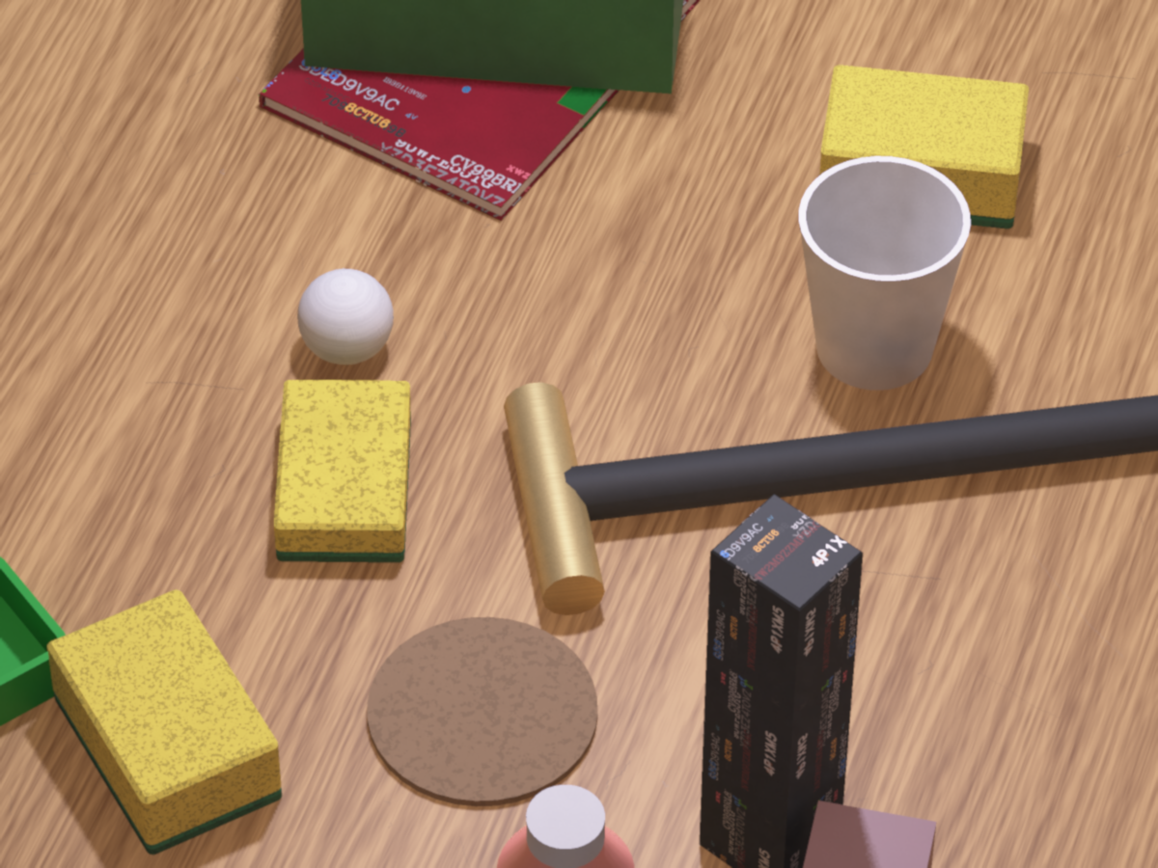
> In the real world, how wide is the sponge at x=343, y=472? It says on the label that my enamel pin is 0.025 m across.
about 0.06 m
